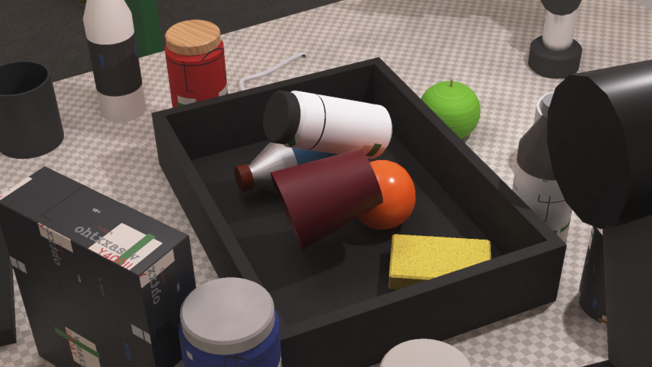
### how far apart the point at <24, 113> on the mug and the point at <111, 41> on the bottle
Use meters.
0.138

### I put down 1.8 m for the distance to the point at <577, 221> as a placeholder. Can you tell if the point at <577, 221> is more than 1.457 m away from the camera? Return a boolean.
False

